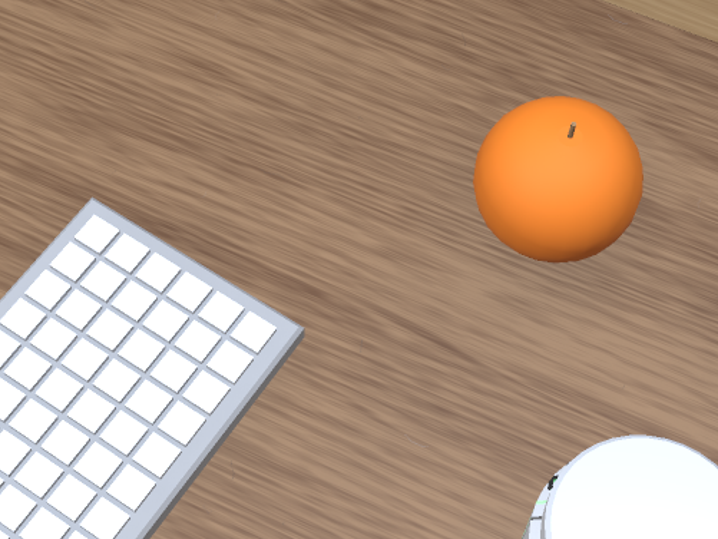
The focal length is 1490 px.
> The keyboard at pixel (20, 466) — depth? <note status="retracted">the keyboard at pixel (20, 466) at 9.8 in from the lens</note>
26.5 in.
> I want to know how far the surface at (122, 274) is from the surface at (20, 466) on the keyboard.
4.2 in.
